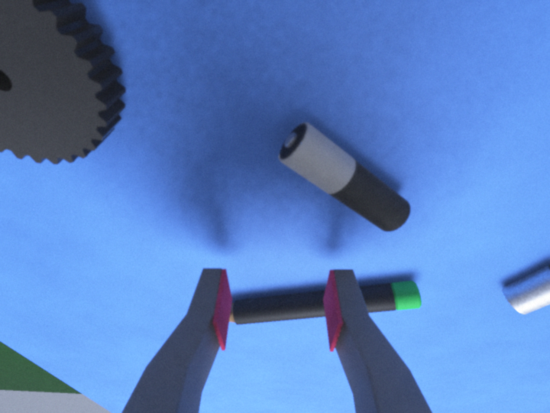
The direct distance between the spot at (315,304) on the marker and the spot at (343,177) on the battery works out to 8.5 centimeters.
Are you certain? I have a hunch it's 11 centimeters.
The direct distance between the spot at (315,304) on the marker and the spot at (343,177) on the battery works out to 8.5 centimeters.
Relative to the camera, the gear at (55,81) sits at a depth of 7.2 centimeters.
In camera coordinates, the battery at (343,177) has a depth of 8.8 centimeters.
